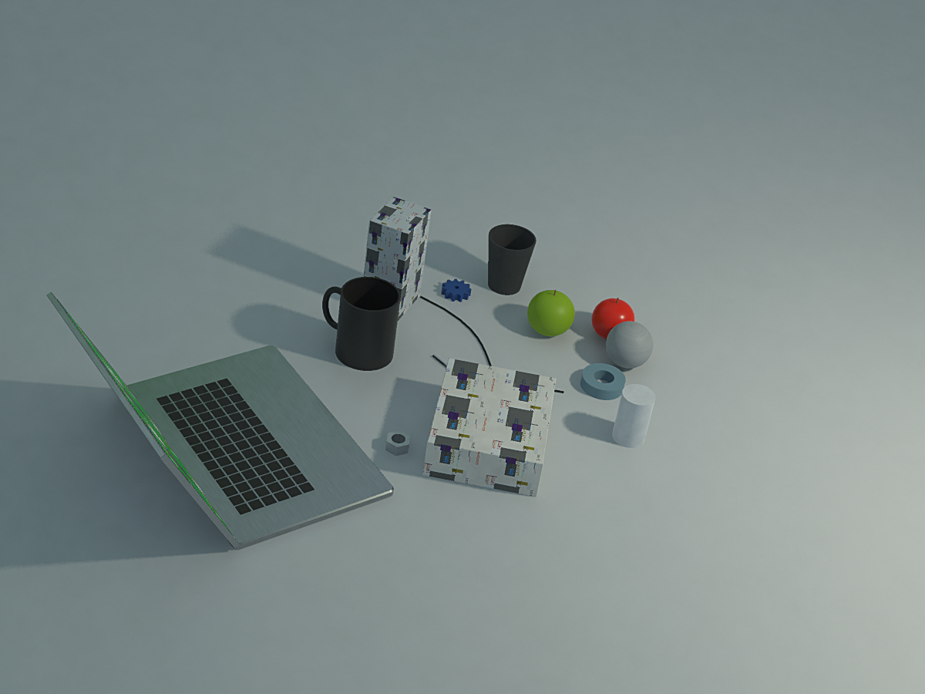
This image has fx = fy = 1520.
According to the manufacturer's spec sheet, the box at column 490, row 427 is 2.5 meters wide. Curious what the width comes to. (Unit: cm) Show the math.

2.5 meters can't be right, so I'll go by the picture.
Depth ≈ 212.7 cm
Edges: (434, 416), (546, 437)
Apparent size = √((546 - 434)² + (437 - 416)²) = 114 px
Real size = depth · apparent size / focal length = 212.7 · 114 / 1520 = 16.0 cm
